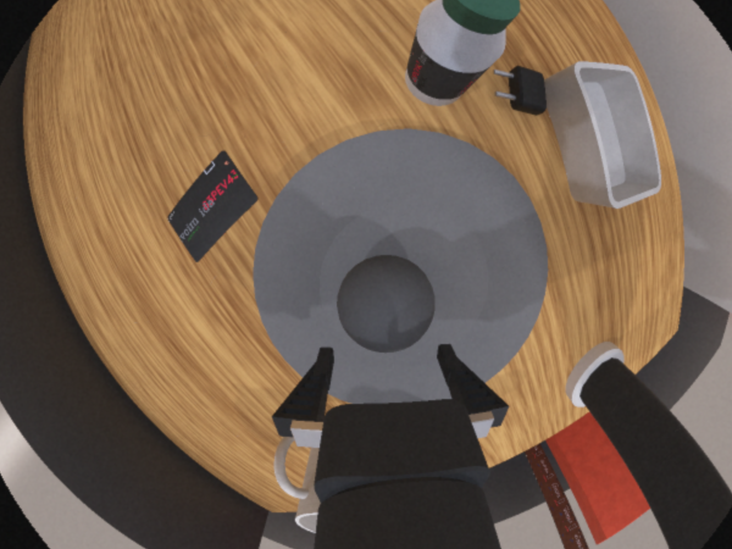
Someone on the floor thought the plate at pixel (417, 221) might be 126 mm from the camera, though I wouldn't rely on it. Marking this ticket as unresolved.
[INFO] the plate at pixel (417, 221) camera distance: 180 mm
